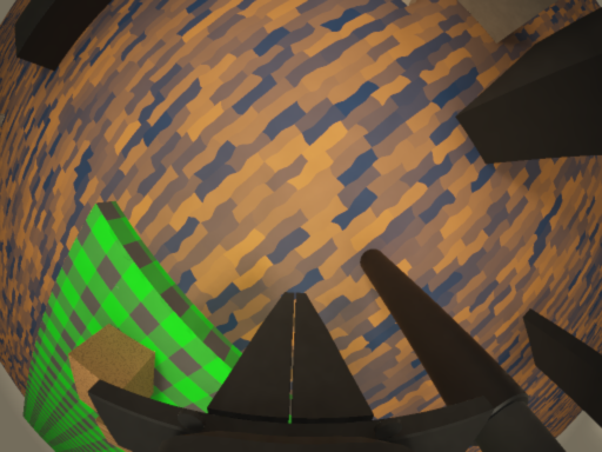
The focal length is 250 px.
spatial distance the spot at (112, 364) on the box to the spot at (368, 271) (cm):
69
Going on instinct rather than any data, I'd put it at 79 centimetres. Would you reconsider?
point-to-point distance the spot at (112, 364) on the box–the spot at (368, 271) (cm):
69
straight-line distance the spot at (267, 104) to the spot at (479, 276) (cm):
106
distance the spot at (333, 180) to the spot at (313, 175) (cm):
7
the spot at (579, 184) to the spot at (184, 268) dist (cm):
205
